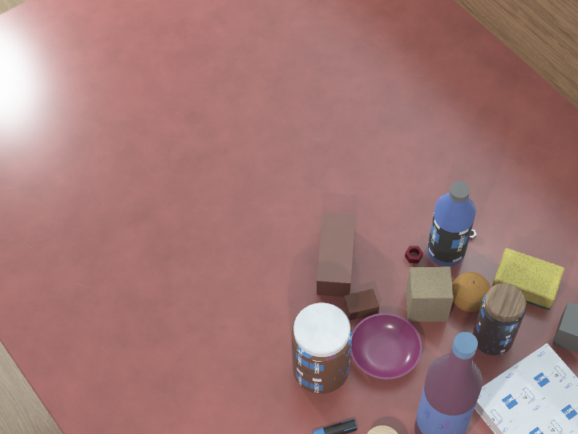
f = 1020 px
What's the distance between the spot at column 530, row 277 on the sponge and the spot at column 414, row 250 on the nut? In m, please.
0.19 meters
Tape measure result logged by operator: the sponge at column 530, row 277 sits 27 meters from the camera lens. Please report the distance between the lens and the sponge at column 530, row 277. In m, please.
I think there's been a mix-up: it looks like 1.62 meters, not 27 meters.
